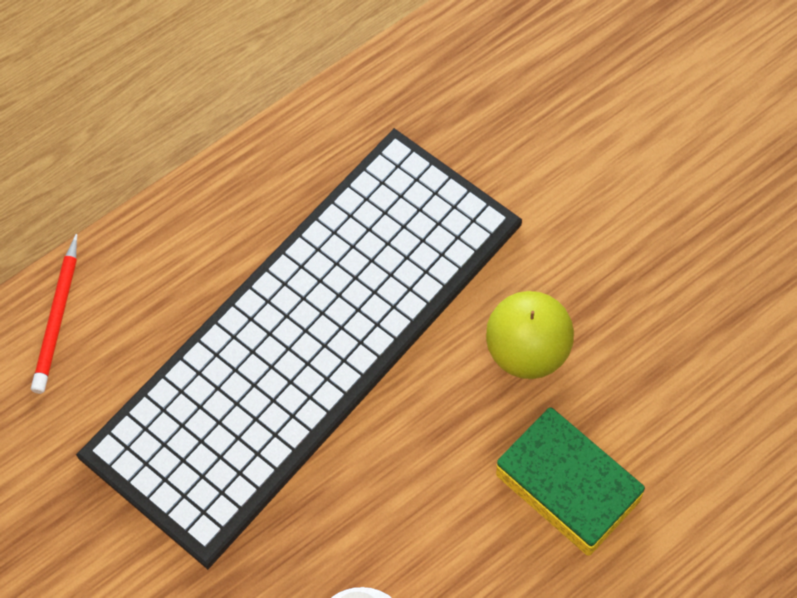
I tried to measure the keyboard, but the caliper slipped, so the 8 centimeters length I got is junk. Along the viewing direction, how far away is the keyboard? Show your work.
True span ≈ 35.8 cm
Edges: (141, 513), (453, 170)
Span in the image = sqrt((453 - 141)^2 + (513 - 170)^2) = 464 px
Focal length ≈ 1600 px
Depth = focal length * true span / span in the image = 1600 * 35.8 / 464 = 123.4 cm
